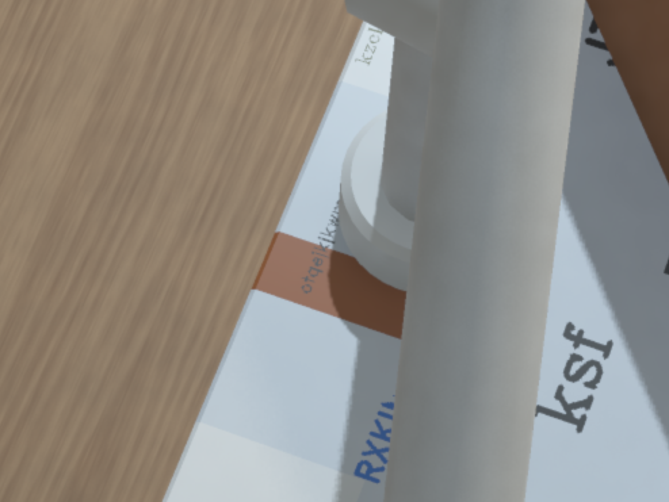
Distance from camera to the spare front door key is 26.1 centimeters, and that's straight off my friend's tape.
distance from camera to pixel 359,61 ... 125.7 centimeters
